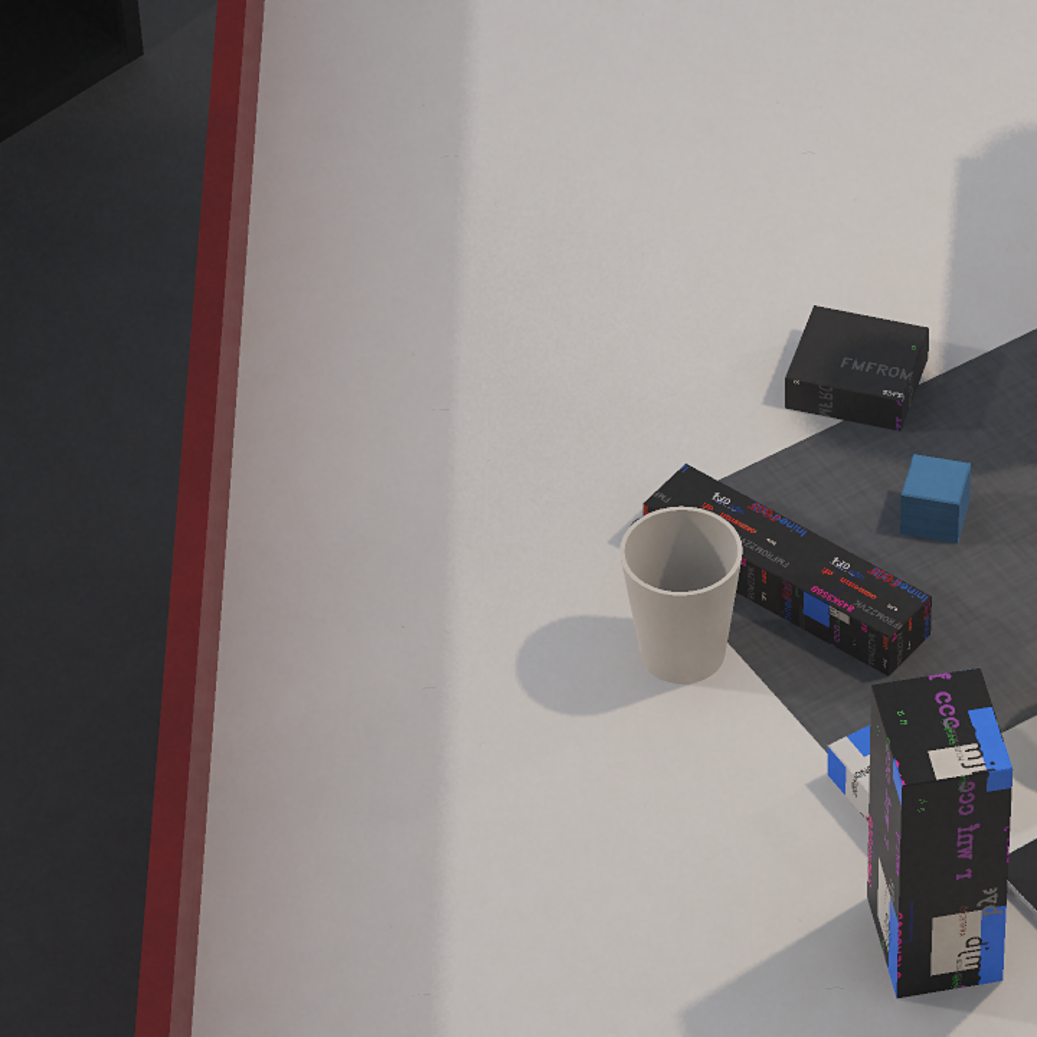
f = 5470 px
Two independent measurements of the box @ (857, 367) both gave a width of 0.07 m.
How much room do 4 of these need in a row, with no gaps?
0.28 m
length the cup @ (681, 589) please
0.09 m
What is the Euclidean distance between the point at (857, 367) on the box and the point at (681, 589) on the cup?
0.19 m
